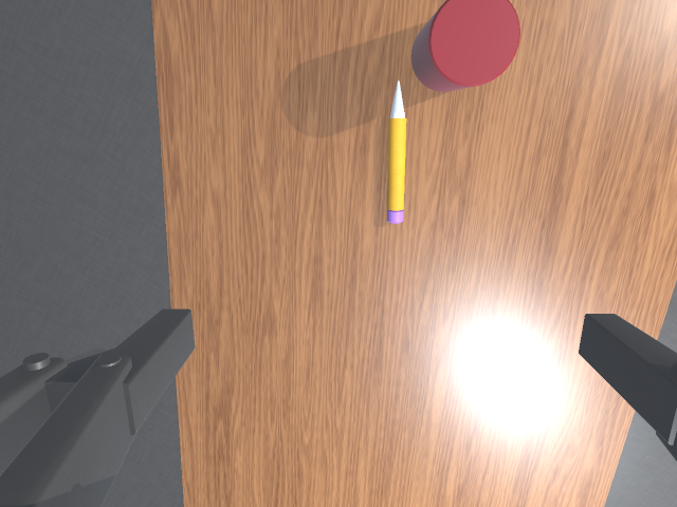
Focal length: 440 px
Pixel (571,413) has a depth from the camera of 33.8 centimeters.
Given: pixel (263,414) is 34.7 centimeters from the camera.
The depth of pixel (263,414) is 34.7 centimeters.
